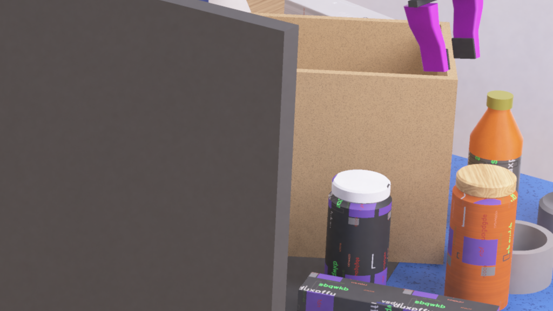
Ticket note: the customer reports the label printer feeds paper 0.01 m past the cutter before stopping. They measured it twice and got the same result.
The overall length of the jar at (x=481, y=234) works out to 0.15 m.
